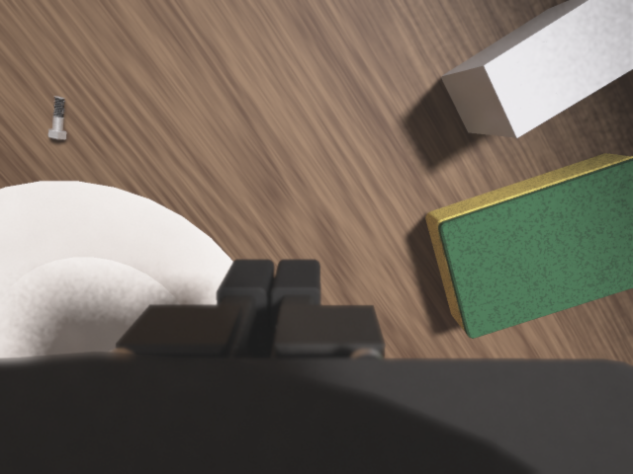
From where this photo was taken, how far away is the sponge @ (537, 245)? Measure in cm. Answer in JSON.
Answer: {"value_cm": 22.2}
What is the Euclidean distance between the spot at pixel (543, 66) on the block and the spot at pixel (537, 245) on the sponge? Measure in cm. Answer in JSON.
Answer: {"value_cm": 9.2}
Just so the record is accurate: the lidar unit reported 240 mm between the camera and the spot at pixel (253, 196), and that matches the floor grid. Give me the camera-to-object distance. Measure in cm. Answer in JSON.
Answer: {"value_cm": 24}
